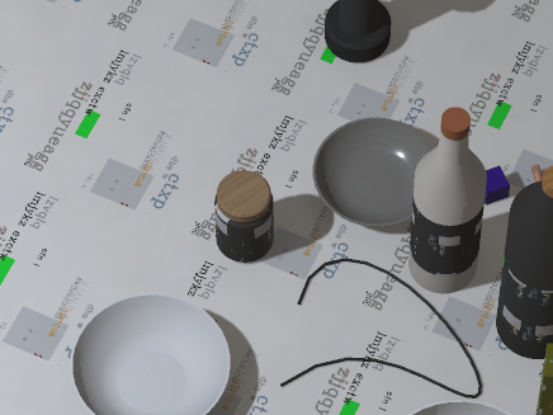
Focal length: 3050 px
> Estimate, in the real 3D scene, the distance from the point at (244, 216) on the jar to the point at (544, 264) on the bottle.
~35 centimetres
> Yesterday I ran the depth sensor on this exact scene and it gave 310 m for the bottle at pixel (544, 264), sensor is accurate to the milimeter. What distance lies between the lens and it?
Roughly 313 centimetres. The 310 m figure must have the wrong number or unit.
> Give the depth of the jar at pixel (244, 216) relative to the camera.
Roughly 329 centimetres.
